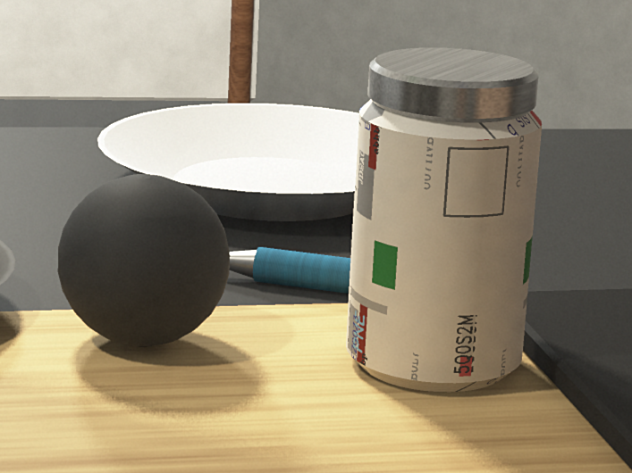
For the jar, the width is 66mm.
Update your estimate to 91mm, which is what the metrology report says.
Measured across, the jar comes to 91mm.
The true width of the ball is 89mm.
